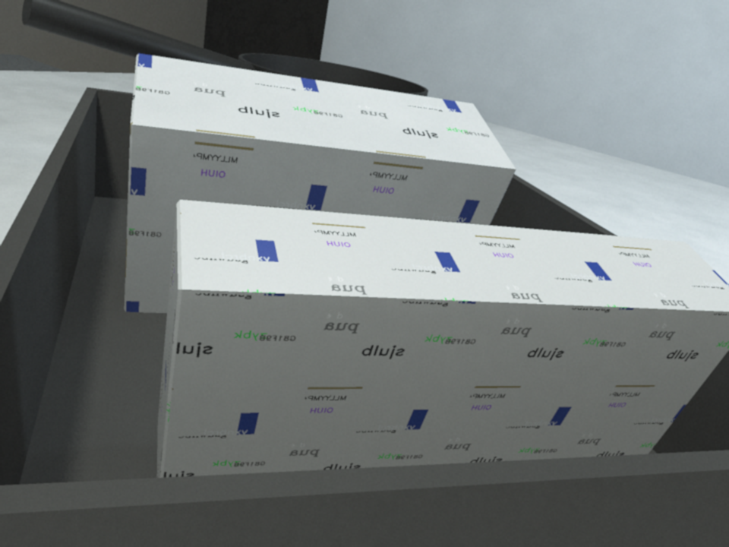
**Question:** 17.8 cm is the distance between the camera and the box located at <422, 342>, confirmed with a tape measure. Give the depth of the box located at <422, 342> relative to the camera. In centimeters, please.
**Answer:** The range from the camera to the box located at <422, 342> is 17.8 cm.

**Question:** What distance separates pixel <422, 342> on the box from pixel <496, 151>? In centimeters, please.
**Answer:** From pixel <422, 342> on the box to pixel <496, 151> it is 16 cm.

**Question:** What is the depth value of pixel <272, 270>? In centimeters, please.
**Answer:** The range from the camera to pixel <272, 270> is 16.2 cm.

